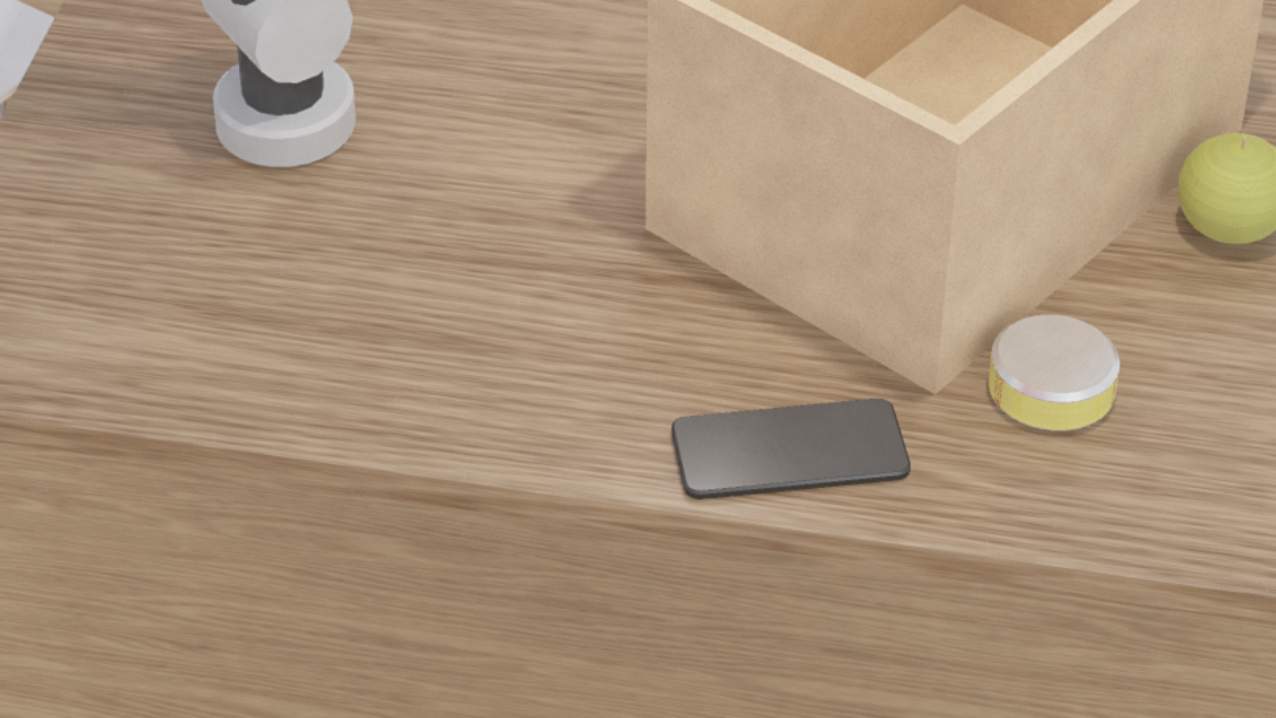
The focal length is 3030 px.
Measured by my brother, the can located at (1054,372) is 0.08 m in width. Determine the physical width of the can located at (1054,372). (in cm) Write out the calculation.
Real span = 8.0 cm (as stated)
No estimate is needed, so the answer is 8.0 cm.
